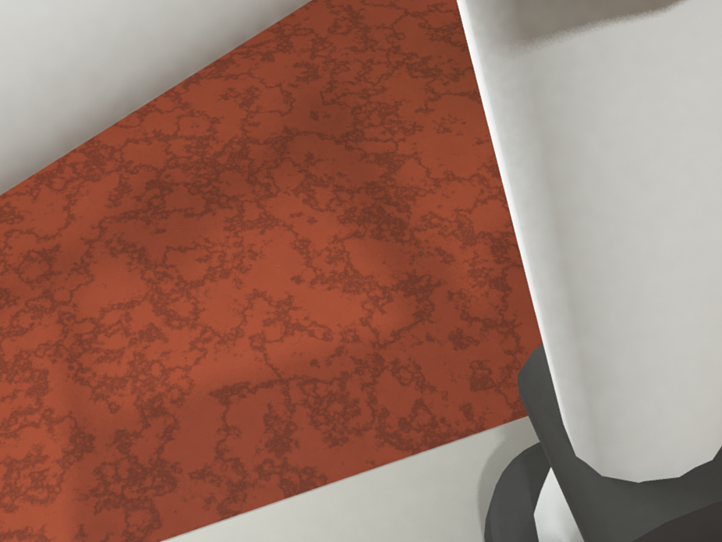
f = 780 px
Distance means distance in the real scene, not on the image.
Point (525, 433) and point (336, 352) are 32 in apart.
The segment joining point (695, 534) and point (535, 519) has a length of 5.2 in.
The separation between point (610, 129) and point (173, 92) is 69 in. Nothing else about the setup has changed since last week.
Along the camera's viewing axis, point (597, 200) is 7.5 in out.
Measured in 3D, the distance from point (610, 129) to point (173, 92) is 69 in.
